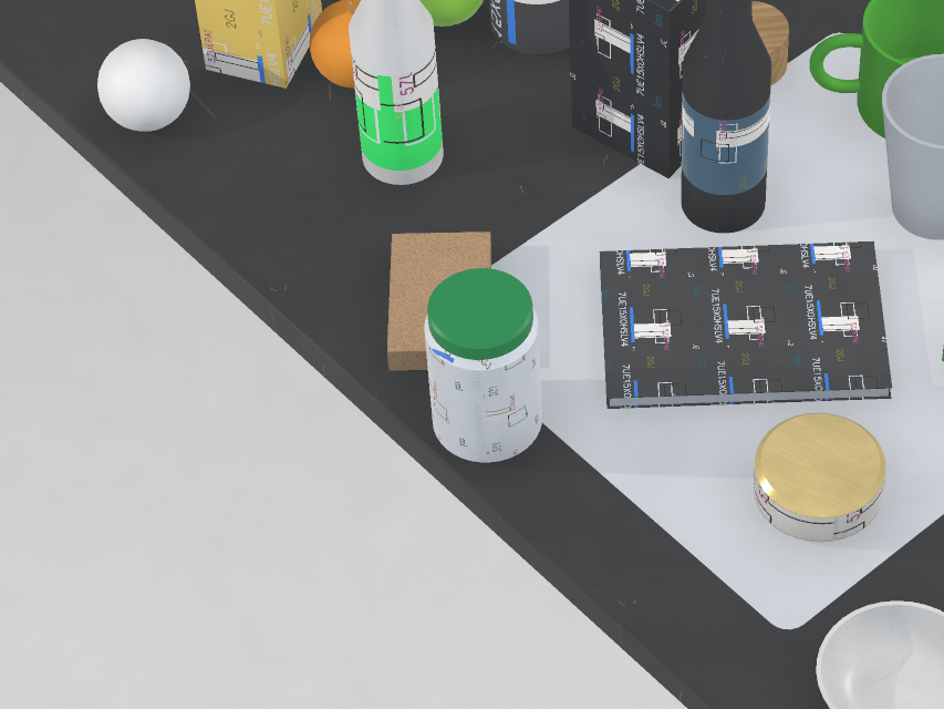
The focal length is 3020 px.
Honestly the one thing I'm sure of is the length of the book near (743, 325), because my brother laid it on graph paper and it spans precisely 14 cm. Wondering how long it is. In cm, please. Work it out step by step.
Physical size = 14.0 cm (given)
There's nothing to calculate: the length is 14.0 cm.
